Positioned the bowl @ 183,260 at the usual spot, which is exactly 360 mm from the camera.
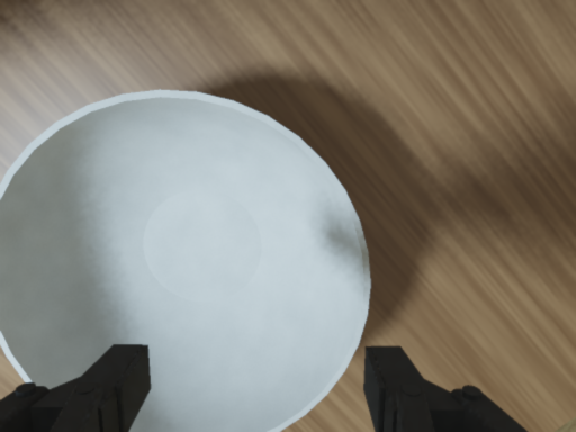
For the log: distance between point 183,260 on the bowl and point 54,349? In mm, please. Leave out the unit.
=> 109
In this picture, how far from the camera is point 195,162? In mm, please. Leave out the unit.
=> 334
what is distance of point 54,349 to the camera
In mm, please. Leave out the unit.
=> 308
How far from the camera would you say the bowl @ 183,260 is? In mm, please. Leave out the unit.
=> 360
